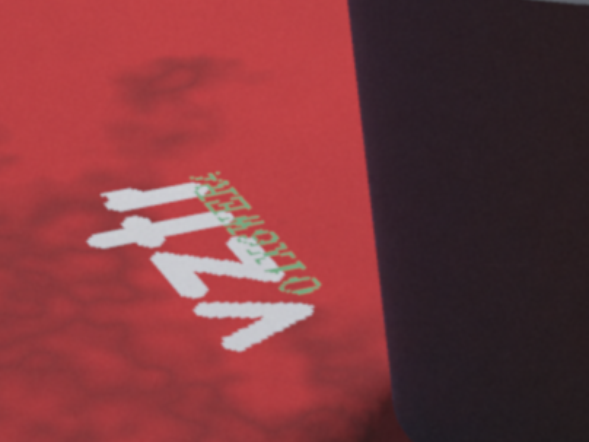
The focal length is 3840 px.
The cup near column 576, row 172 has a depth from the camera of 0.56 m.
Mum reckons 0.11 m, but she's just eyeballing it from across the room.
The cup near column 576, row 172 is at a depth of 0.56 m.
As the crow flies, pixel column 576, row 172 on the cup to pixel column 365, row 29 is 0.04 m.
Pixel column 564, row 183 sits 0.56 m from the camera.
